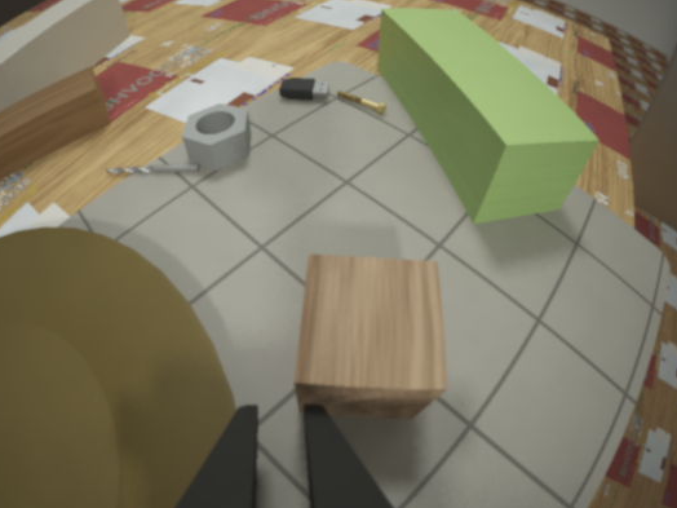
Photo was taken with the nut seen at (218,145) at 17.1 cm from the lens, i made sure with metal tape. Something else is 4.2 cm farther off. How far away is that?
21.3 cm

